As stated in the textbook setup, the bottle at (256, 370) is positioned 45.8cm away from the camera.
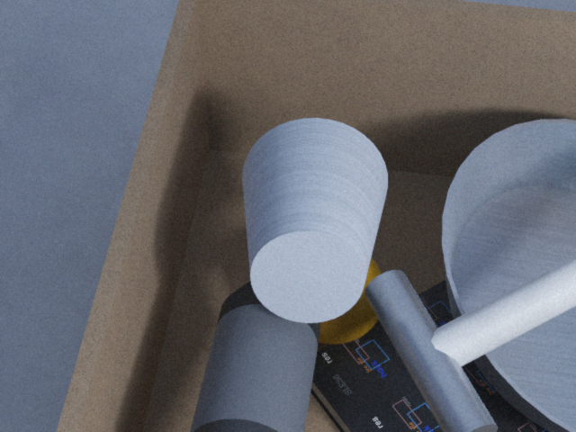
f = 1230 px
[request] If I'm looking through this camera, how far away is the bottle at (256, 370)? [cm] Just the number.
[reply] 45.8
